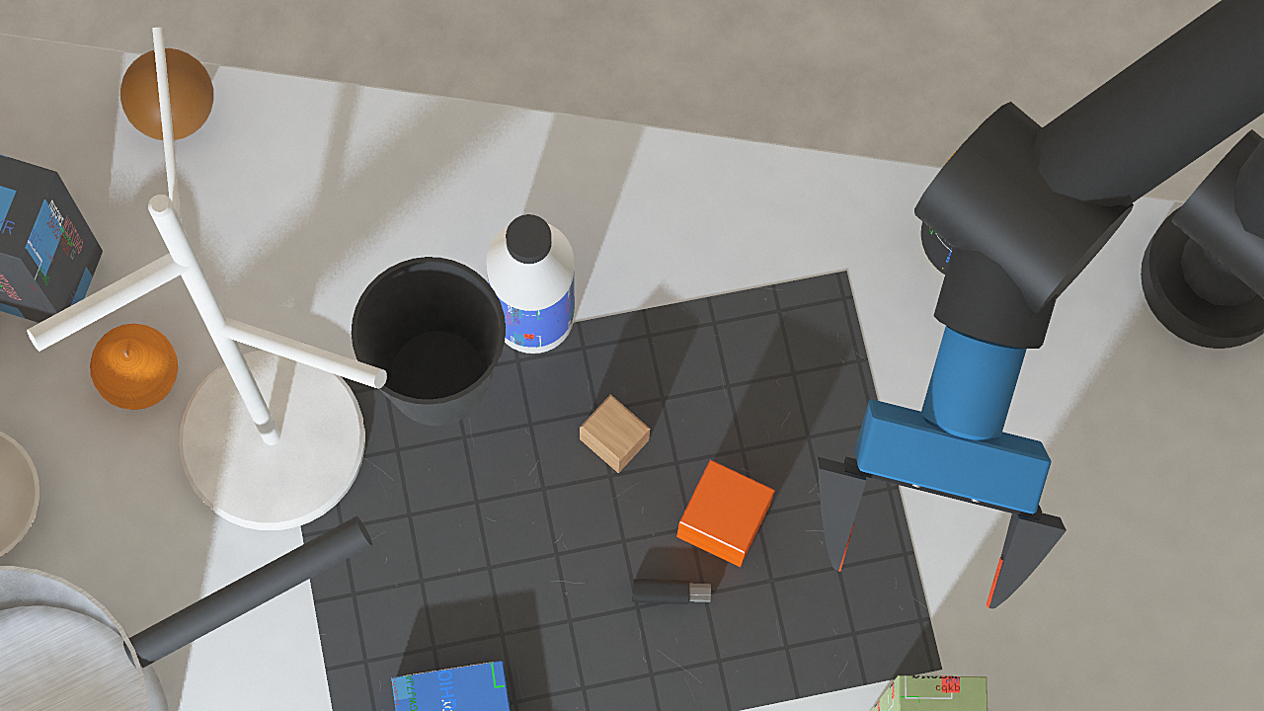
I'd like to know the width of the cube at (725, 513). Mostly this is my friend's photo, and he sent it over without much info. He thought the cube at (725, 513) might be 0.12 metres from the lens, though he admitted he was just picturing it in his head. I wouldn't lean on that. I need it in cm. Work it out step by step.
Depth ≈ 171.6 cm
Opposite edges: (691, 497), (757, 528)
Size in pixels = √((757 − 691)² + (528 − 497)²) = 73 px
Focal length ≈ 2500 px
Actual size = depth × size in pixels / focal length = 171.6 × 73 / 2500 = 5.0 cm
